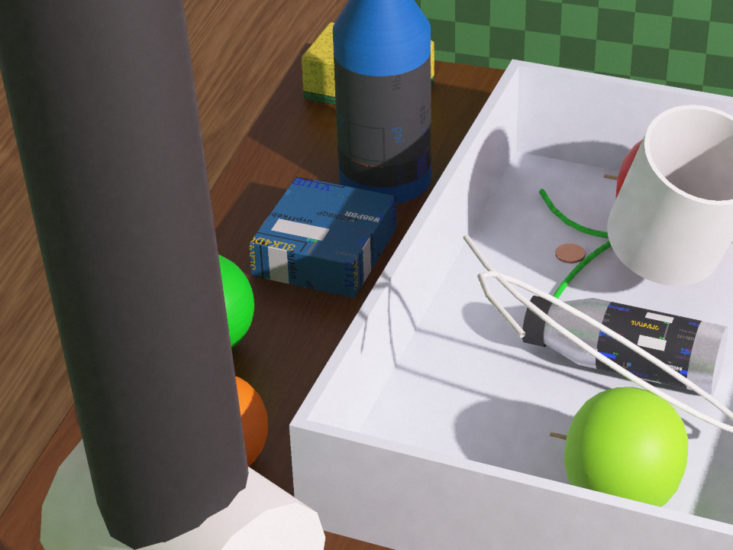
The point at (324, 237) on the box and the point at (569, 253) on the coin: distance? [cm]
16.5
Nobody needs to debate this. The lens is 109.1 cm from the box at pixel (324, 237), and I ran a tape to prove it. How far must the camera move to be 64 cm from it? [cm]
45.1
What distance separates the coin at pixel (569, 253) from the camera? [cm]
110.8
